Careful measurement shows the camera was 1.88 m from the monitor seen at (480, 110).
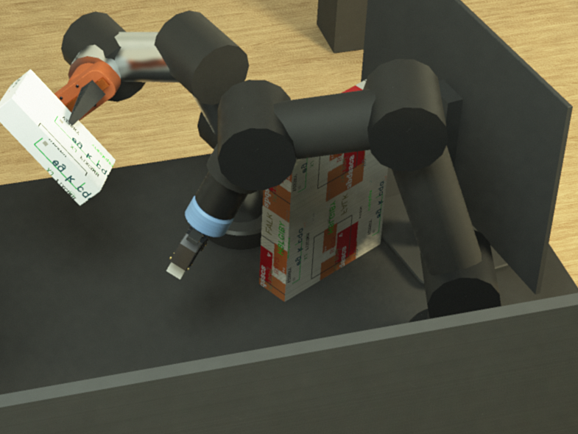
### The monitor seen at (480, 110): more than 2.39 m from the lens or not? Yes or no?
no

